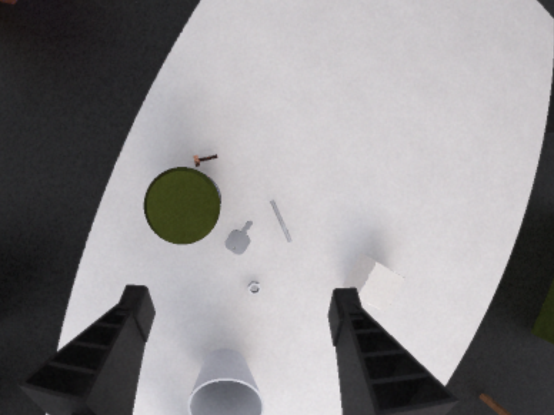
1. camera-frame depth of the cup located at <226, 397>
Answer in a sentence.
It's about 39.8 centimeters away.
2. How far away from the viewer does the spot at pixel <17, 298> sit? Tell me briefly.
Somewhere near 108.3 centimeters.
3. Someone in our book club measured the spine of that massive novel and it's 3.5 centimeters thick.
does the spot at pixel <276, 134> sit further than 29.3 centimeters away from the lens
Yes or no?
yes
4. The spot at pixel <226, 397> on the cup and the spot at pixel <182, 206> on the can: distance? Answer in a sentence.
My estimate is 28.5 centimeters.
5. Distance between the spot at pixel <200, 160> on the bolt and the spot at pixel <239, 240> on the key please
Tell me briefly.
Looks like 11.2 centimeters.
